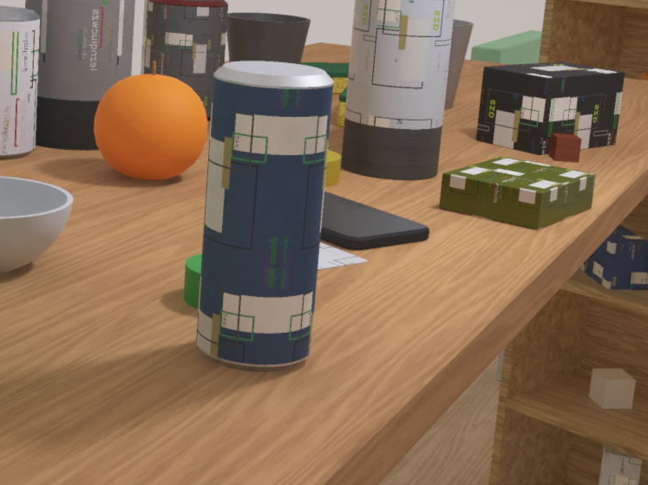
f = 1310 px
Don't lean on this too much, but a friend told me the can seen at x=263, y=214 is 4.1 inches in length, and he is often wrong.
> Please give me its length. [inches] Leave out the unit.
5.4
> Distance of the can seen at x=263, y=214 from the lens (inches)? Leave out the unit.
22.3
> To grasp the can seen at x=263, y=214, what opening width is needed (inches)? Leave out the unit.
2
